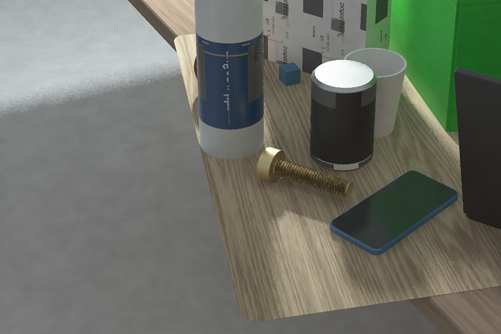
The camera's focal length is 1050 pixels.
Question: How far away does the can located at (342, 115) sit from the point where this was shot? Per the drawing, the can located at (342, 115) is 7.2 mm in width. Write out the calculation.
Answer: 7.2 mm can't be right, so I'll go by the picture.
Physical span ≈ 7.2 cm
Endpoints: (310, 115), (374, 116)
Span in pixels = √((374 − 310)² + (116 − 115)²) = 64 px
Depth = focal length × physical span ÷ span in pixels = 1050 × 7.2 ÷ 64 = 118.1 cm
